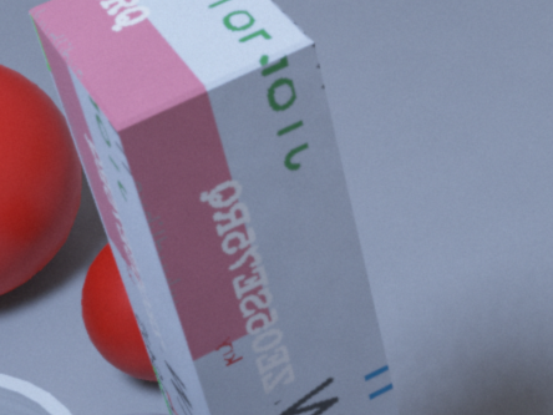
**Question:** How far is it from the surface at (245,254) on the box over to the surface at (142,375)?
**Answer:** 171 mm

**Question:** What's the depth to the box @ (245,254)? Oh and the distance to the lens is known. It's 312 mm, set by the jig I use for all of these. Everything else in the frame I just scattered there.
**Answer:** 312 mm

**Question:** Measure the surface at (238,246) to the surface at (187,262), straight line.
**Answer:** 10 mm

